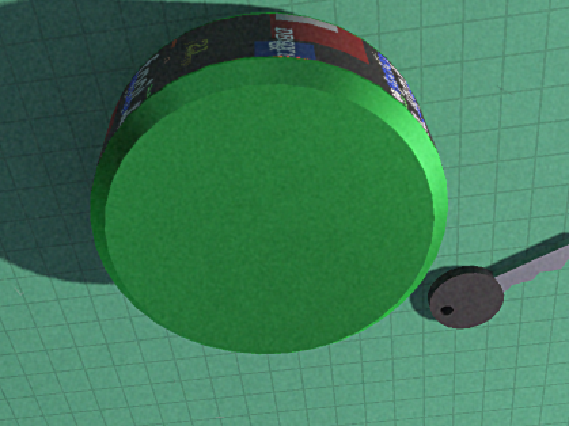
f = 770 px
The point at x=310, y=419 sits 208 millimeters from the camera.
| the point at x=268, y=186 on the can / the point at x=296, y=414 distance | 94 millimeters |
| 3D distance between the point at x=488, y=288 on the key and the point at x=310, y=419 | 62 millimeters |
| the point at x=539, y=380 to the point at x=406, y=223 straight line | 88 millimeters |
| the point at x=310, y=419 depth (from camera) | 208 millimeters |
